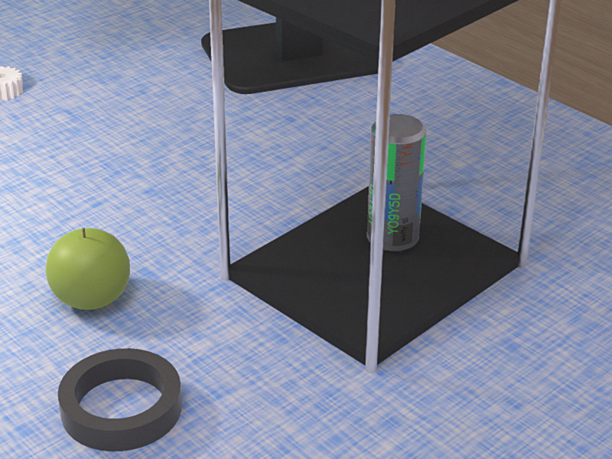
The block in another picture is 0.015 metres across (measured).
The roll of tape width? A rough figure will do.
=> 0.1 metres wide.
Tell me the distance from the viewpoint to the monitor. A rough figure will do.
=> 1.59 metres from the camera.
